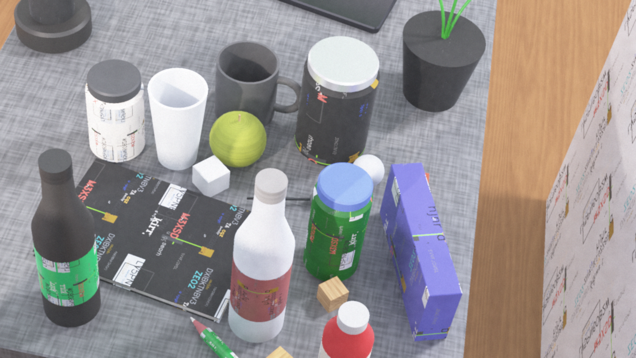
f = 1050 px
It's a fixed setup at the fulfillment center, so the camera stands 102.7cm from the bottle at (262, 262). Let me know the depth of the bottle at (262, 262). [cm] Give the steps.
Depth = 102.7 cm (as stated)
There's nothing to calculate: the depth is 102.7 cm.
